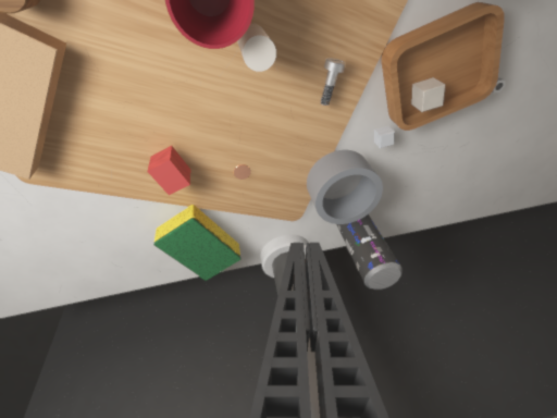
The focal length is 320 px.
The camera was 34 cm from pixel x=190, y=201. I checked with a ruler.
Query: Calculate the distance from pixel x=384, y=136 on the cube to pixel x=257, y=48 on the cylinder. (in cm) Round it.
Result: roughly 16 cm
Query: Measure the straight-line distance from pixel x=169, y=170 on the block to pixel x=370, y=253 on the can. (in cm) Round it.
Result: roughly 21 cm
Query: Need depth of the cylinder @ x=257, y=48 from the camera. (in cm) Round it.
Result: roughly 22 cm
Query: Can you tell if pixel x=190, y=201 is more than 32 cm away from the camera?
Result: yes
